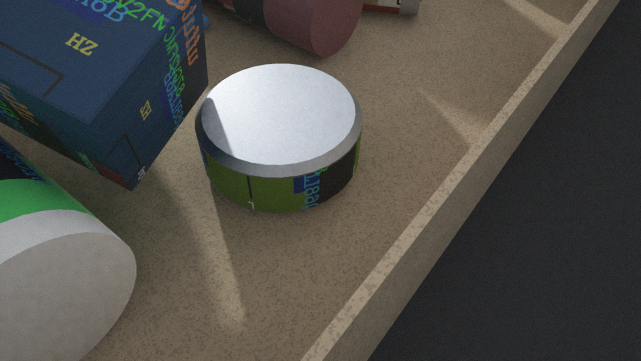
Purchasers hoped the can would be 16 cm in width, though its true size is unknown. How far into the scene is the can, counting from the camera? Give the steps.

Real size ≈ 7.8 cm
Opposite edges: (197, 138), (360, 138)
Size in pixels = 360 − 197 = 163 px
Focal length ≈ 450 px
Distance = focal length × real size ÷ size in pixels = 450 × 7.8 ÷ 163 = 21.5 cm
